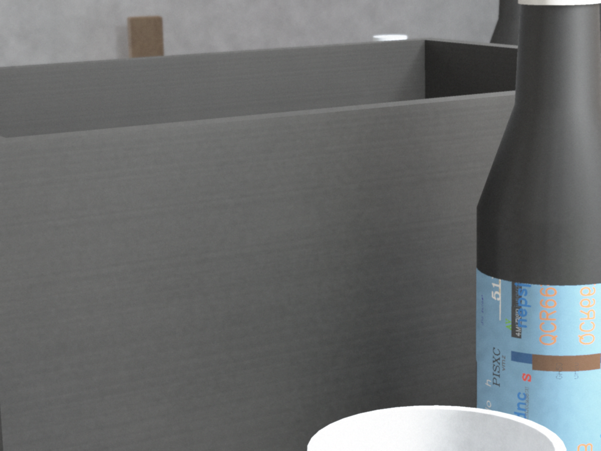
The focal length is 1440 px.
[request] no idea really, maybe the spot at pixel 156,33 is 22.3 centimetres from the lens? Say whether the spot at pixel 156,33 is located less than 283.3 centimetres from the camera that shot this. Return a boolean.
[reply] False
